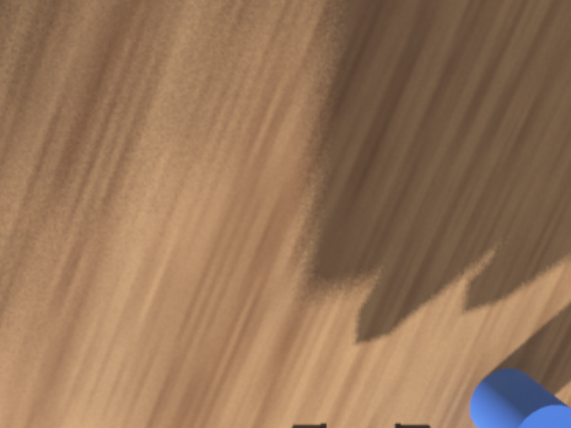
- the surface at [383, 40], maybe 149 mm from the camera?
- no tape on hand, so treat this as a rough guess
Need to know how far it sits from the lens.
153 mm
